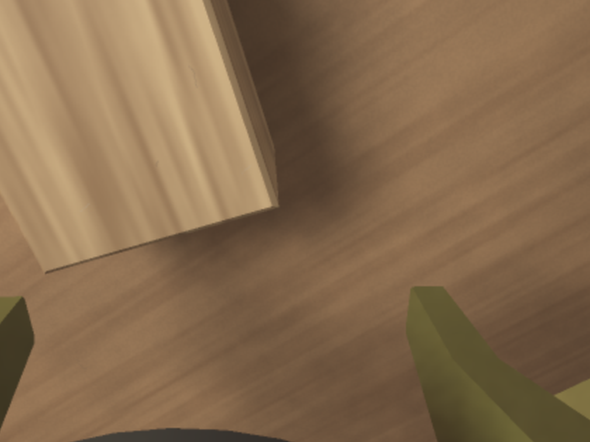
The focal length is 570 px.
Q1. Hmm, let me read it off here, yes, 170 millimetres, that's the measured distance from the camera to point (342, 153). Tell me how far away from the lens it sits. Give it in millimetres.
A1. The distance between the lens and point (342, 153) is 170 millimetres.

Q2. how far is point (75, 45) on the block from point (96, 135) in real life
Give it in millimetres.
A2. The 3D distance between point (75, 45) on the block and point (96, 135) comes to 19 millimetres.

